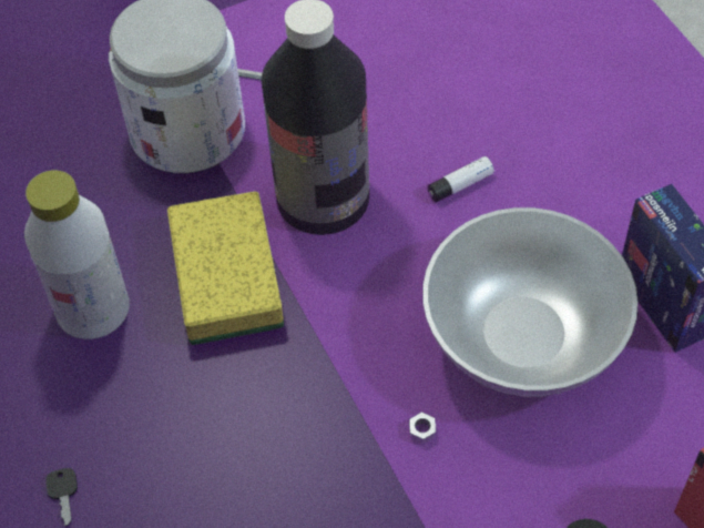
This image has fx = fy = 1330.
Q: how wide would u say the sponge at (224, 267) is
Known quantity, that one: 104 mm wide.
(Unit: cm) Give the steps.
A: True size = 10.4 cm (your figure)
So the width is 10.4 cm.
